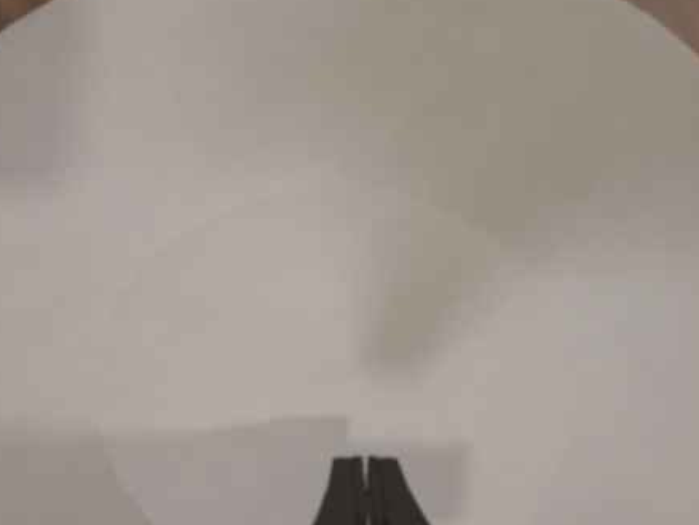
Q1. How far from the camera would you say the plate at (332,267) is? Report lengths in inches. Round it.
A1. 5

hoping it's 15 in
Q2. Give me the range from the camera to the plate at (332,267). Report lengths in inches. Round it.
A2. 5

